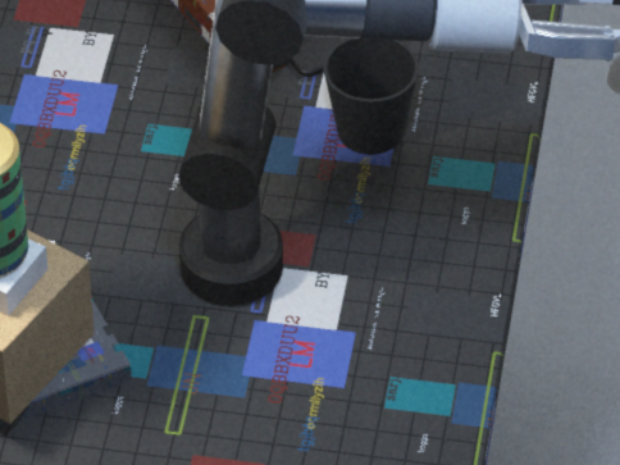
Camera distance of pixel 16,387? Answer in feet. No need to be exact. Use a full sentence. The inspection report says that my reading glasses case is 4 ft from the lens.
The range from the camera to pixel 16,387 is 9 ft.
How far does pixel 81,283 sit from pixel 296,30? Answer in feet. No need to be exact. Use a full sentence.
The direct distance between pixel 296,30 and pixel 81,283 works out to 1 ft.
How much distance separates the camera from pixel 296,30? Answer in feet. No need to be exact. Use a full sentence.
The camera sees pixel 296,30 at a depth of 9 ft.
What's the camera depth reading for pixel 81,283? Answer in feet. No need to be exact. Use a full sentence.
Pixel 81,283 has a depth from the camera of 10 ft.
